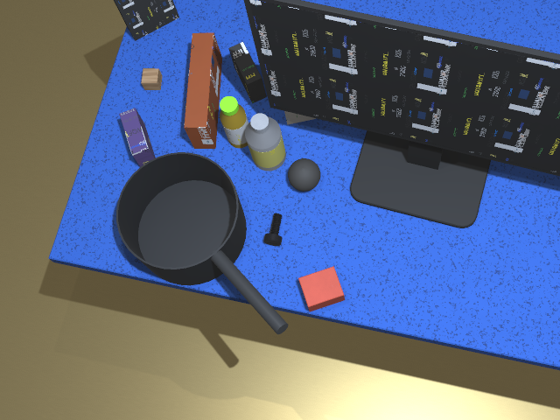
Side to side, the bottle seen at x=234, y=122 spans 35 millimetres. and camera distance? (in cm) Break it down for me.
Real size ≈ 3.5 cm (as stated)
Opposite edges: (223, 125), (246, 118)
Size in pixels = √((246 - 223)² + (125 - 118)²) = 24 px
Focal length ≈ 800 px
Distance from the camera = focal length × real size / size in pixels = 800 × 3.5 / 24 = 116.7 cm
